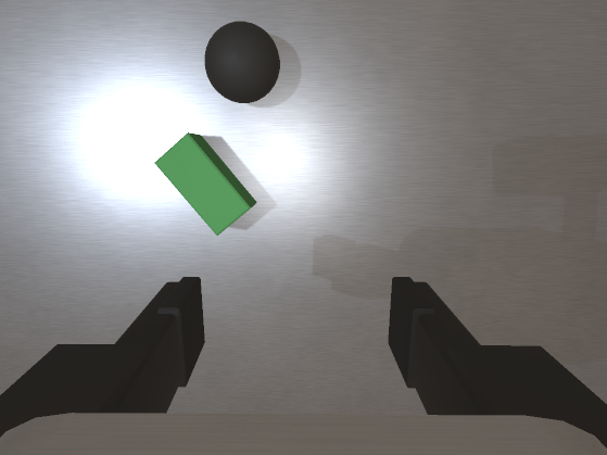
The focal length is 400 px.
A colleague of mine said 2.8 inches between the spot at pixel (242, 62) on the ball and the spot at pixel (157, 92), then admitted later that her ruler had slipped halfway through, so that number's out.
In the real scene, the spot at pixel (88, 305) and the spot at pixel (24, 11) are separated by 7.1 inches, point to point.
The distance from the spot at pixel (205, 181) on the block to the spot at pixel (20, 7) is 6 inches.
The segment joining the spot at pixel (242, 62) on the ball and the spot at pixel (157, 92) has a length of 2.7 inches.
